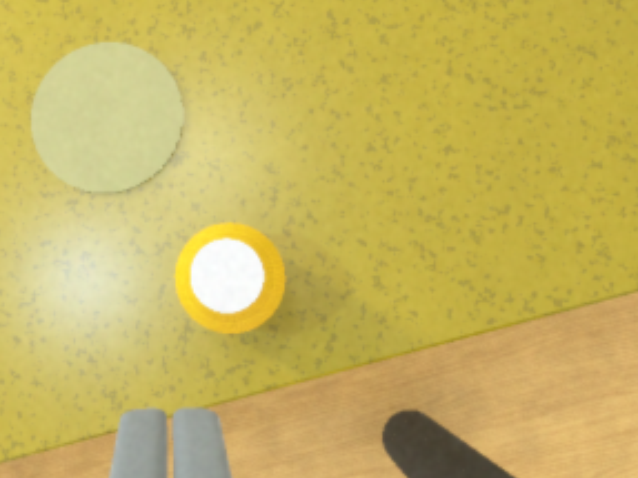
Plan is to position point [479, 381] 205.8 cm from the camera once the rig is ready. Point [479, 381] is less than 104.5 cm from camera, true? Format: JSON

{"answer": false}

